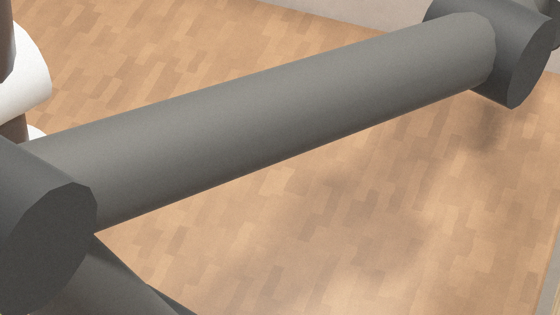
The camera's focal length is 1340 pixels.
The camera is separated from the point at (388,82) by 83.8 centimetres.
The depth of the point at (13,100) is 106.4 centimetres.
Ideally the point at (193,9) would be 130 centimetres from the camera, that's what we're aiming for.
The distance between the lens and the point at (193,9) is 134.1 centimetres.
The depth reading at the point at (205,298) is 109 centimetres.
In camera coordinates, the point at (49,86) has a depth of 108.4 centimetres.
